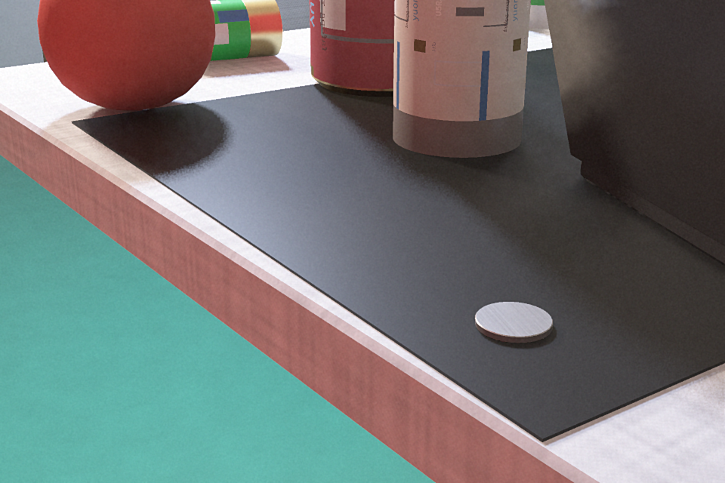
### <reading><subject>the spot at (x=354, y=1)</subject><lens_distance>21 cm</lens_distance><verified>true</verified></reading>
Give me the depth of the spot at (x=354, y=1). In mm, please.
210 mm

